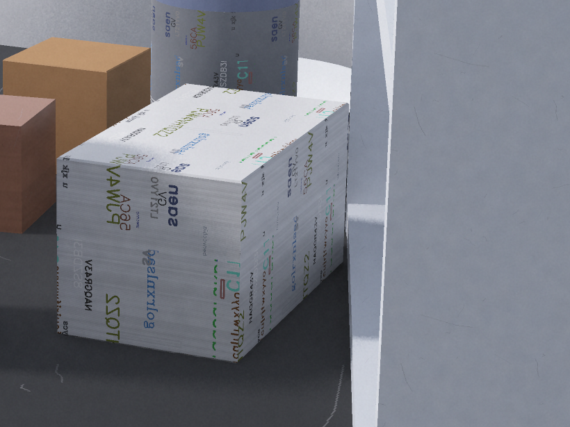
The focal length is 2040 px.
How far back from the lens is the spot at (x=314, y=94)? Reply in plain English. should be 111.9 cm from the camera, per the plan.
About 113 cm.
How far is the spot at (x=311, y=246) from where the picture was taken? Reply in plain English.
83.3 cm.
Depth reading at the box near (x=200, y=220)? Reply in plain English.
It's about 75.4 cm away.
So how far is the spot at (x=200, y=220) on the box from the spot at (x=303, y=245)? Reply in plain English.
Roughly 8 cm.
